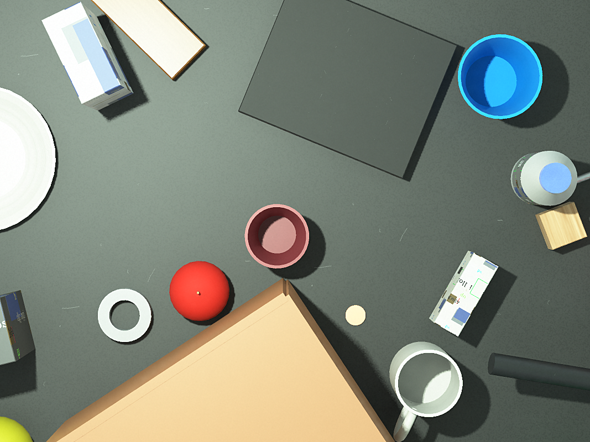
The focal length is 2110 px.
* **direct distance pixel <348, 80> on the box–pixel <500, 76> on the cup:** 16 centimetres.
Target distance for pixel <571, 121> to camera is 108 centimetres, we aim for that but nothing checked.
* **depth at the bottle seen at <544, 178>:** 206 centimetres.
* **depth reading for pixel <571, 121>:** 221 centimetres.
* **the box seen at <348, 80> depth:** 218 centimetres.
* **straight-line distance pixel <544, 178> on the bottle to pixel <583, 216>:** 17 centimetres.
